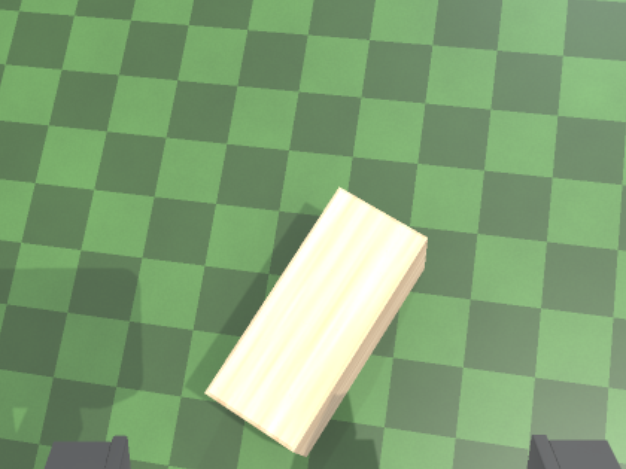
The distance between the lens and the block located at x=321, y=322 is 248 mm.
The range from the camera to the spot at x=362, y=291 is 250 mm.
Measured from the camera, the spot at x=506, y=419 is 275 mm away.
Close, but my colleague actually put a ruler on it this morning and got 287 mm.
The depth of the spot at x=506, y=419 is 287 mm.
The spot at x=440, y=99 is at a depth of 318 mm.
